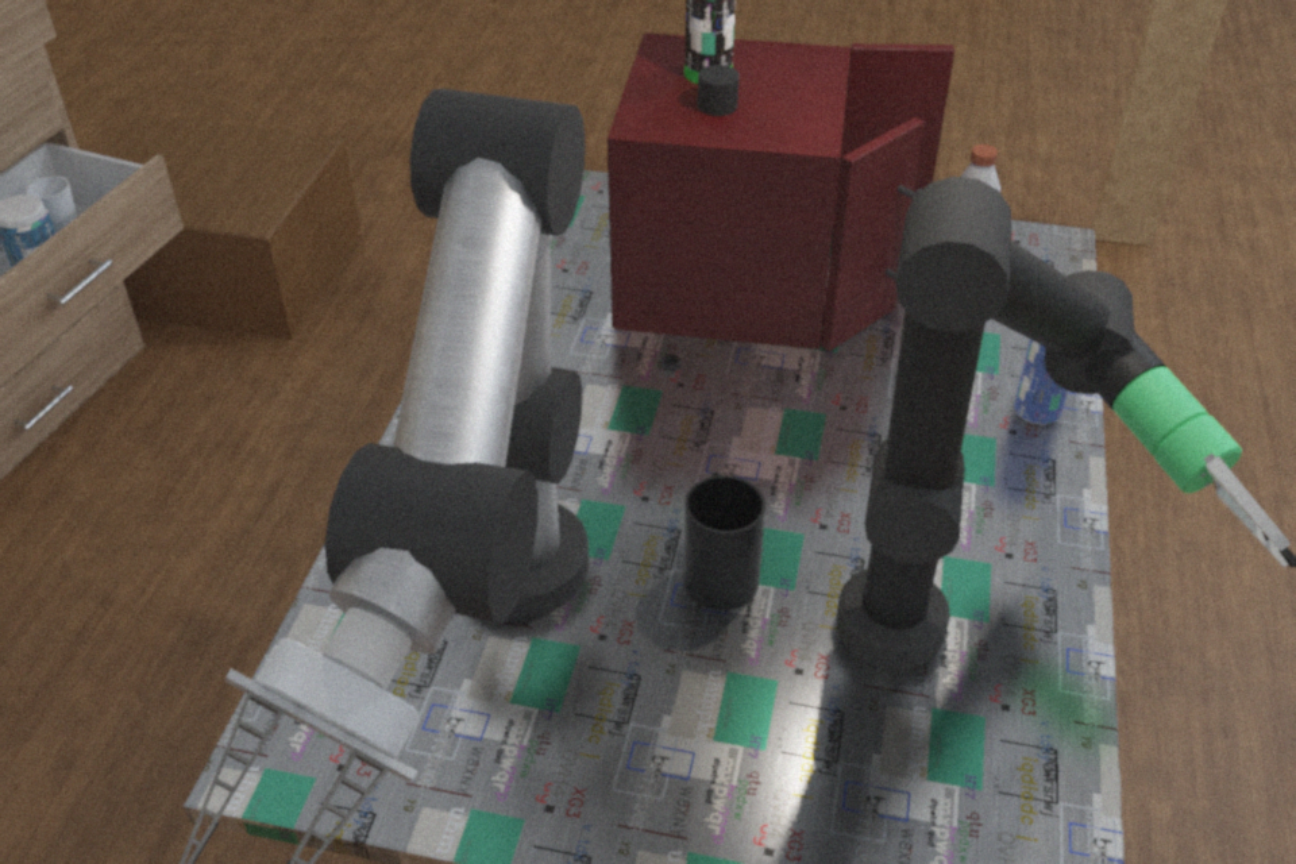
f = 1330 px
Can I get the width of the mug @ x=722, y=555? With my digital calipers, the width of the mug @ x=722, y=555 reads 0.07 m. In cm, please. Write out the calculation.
True size = 7.0 cm (given)
Answer: 7.0 cm
